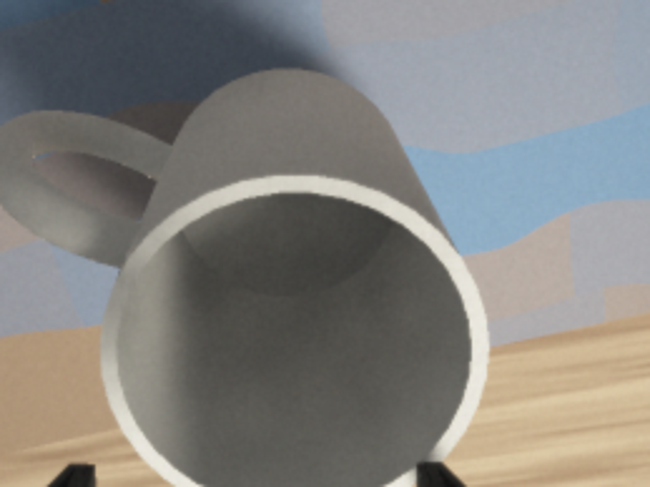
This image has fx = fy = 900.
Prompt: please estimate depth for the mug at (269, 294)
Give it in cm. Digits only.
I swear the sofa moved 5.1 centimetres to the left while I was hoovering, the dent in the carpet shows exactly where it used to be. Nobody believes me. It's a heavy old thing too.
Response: 26.7

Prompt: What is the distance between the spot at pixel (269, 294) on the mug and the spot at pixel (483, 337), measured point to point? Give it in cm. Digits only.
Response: 11.4

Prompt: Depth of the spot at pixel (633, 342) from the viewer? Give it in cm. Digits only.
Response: 28.6

